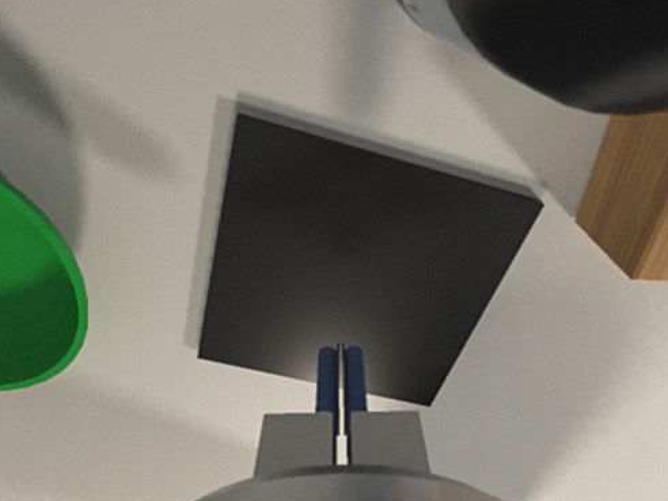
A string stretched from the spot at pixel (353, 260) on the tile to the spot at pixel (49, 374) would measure 114 mm.
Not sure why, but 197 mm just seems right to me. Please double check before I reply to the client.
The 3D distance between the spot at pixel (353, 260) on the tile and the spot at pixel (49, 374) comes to 114 mm.
